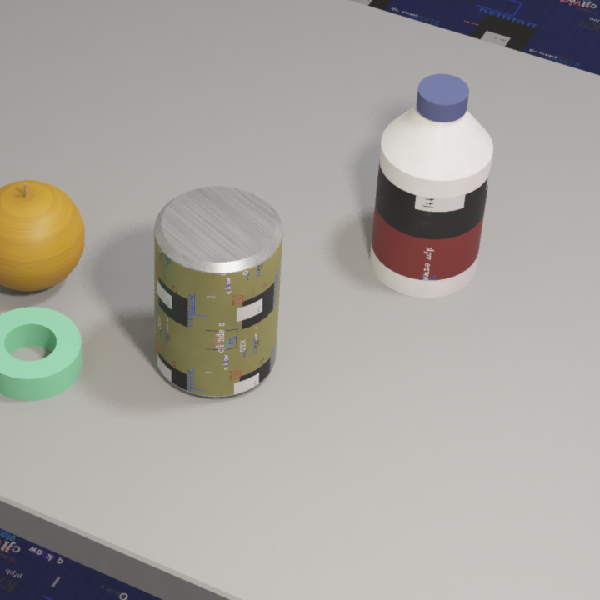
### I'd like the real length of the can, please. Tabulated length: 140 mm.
That's given as 140 mm.

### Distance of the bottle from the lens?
That's 1377 mm.

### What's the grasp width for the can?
81 mm wide.

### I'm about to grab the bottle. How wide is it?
73 mm wide.

